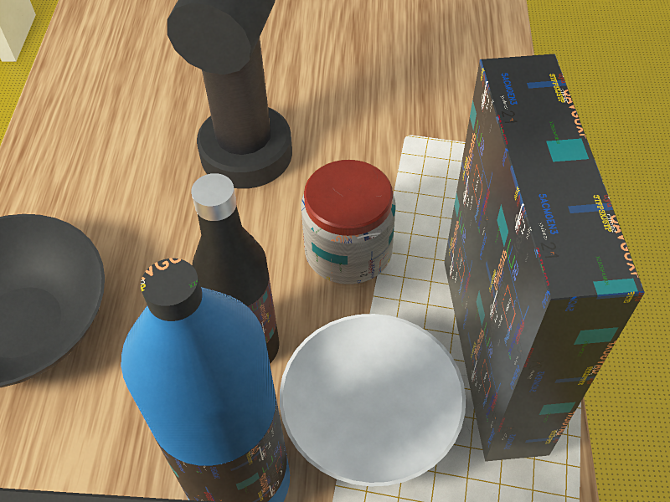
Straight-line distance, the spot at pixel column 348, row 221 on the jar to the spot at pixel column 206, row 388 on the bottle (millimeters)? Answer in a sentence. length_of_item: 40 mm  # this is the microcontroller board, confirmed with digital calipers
The Euclidean distance from the spot at pixel column 348, row 221 on the jar to the spot at pixel column 206, row 388 on the bottle measures 292 mm.
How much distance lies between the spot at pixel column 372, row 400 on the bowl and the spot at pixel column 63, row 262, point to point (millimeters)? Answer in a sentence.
In the real scene, the spot at pixel column 372, row 400 on the bowl and the spot at pixel column 63, row 262 are separated by 337 mm, point to point.
